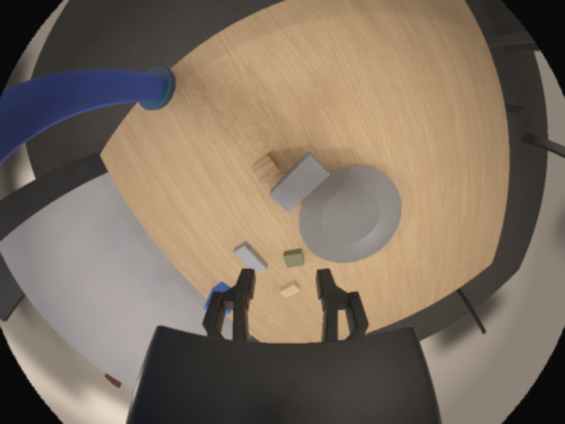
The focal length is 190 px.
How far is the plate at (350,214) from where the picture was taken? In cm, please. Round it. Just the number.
36

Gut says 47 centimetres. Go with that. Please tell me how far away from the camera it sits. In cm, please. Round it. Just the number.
36

